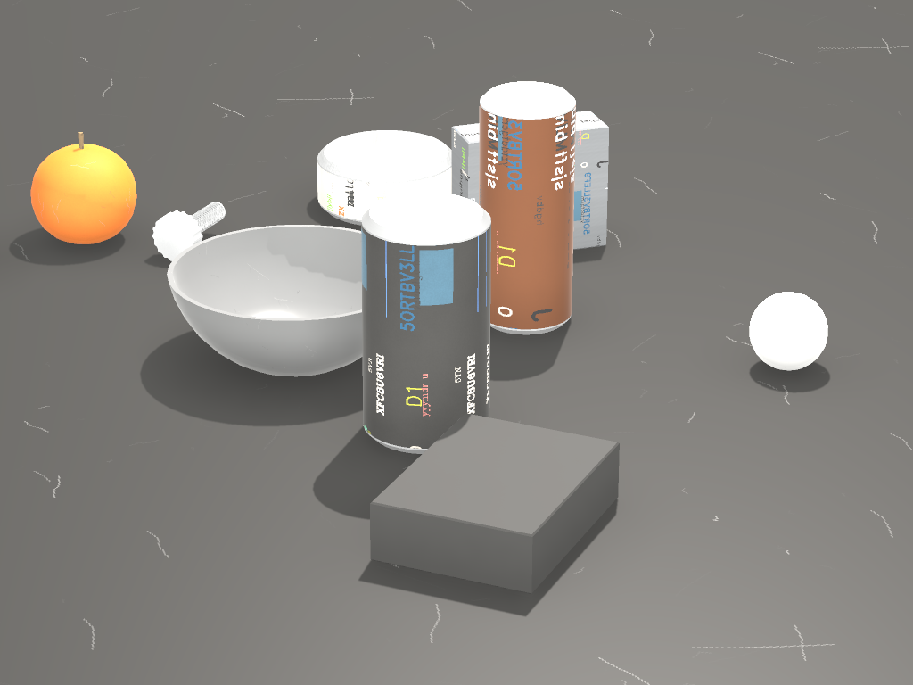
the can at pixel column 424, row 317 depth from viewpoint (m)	1.57
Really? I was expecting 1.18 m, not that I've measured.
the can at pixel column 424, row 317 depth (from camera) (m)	1.57
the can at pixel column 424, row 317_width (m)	0.07
